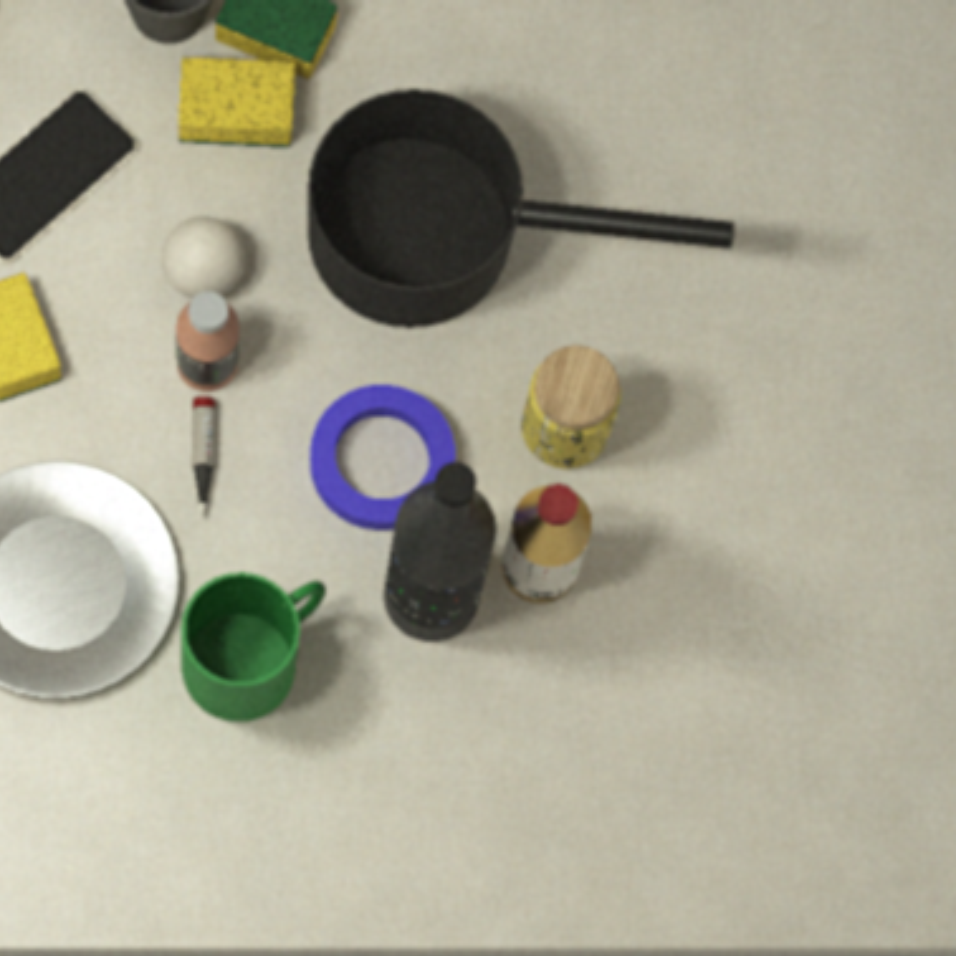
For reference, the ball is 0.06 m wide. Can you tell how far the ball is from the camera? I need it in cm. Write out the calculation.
Actual size ~ 6.0 cm (given)
Endpoints: (163, 256), (244, 256)
Size in pixels = 244 - 163 = 81 px
Focal length ~ 4150 px
Distance from the camera = focal length * actual size / size in pixels = 4150 * 6.0 / 81 = 307.4 cm
